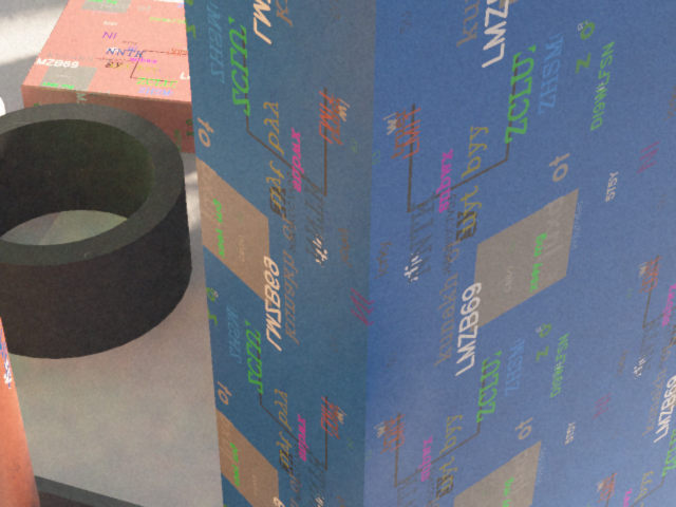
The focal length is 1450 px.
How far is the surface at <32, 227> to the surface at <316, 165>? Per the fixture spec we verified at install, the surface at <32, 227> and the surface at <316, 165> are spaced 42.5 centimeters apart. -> 42.5 centimeters
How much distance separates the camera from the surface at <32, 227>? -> 68 centimeters
